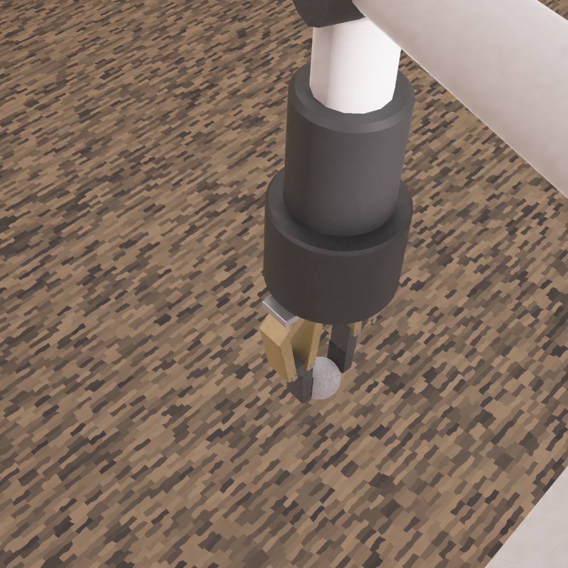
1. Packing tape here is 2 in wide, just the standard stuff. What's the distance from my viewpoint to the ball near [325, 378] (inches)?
Roughly 23.6 in.
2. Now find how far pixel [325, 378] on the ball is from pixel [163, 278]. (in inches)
Somewhere around 57.6 in.
